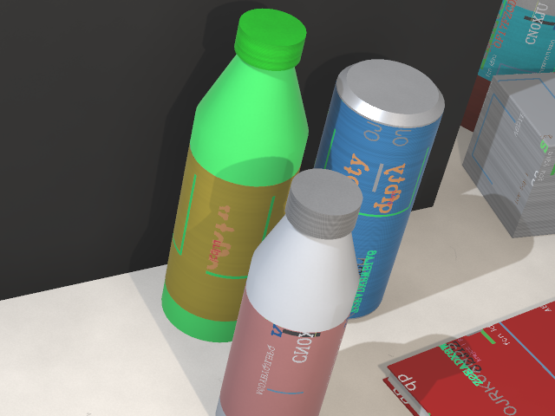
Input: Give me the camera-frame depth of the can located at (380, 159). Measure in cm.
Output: 62.7
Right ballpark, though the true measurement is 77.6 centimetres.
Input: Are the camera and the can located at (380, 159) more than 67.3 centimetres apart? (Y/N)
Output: Y
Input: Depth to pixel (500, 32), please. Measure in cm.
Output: 100.7
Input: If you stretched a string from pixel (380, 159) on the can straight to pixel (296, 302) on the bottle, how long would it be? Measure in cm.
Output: 13
